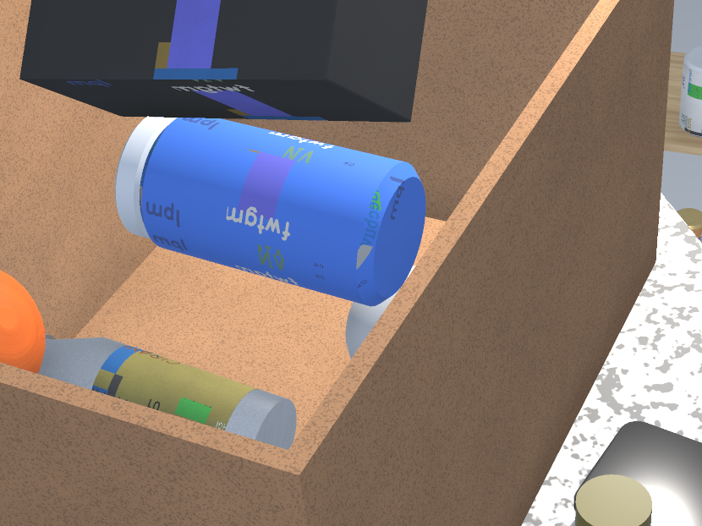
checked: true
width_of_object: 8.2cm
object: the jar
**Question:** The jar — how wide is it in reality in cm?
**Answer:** 8.2 centimeters

